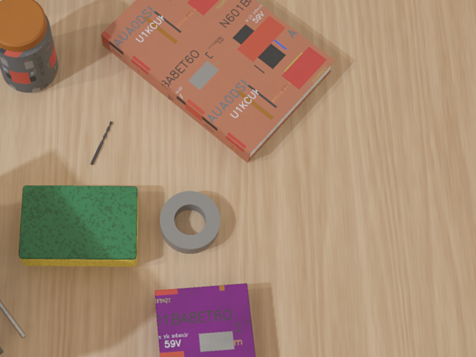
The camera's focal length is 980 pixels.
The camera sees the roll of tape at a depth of 98.7 centimetres.
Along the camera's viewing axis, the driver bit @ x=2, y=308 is 96.4 centimetres out.
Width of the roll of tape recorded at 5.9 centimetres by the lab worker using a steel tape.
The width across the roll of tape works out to 5.9 centimetres.
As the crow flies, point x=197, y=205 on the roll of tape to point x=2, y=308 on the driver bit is 21.6 centimetres.
